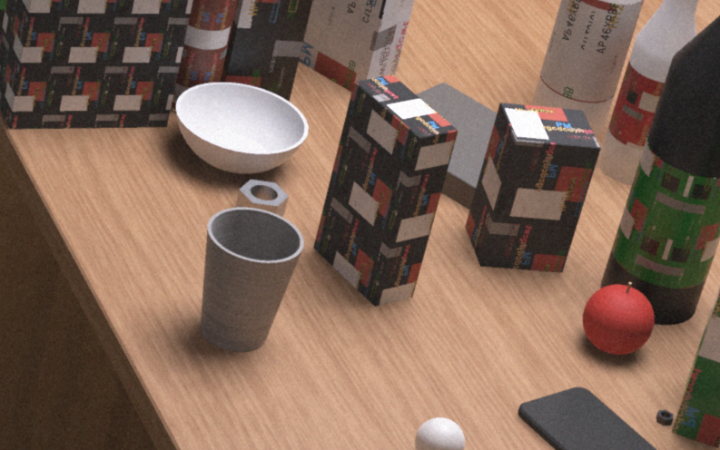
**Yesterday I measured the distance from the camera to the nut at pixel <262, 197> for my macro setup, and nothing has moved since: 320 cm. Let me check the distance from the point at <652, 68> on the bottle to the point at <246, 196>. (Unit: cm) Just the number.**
56

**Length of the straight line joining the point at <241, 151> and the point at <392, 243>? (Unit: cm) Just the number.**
26

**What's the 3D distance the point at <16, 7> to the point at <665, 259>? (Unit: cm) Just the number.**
83

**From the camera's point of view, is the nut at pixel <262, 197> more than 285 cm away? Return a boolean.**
true

